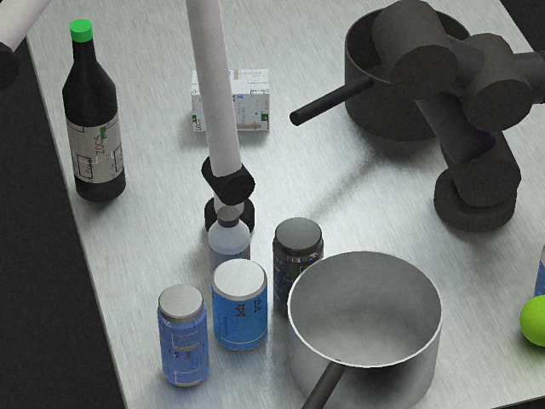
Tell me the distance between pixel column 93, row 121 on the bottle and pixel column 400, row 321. 0.51 m
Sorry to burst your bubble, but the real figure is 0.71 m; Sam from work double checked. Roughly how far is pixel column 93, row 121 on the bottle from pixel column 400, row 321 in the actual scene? 0.71 m
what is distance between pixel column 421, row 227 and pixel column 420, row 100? 0.34 m
